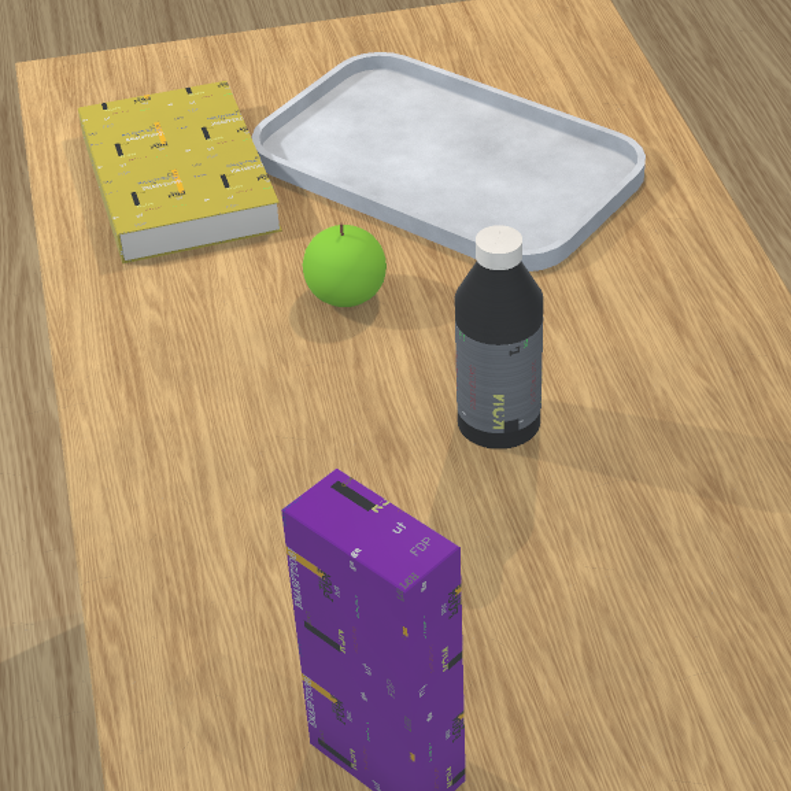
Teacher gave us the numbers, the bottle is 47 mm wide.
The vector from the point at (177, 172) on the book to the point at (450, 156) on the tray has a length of 187 mm.
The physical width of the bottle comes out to 47 mm.
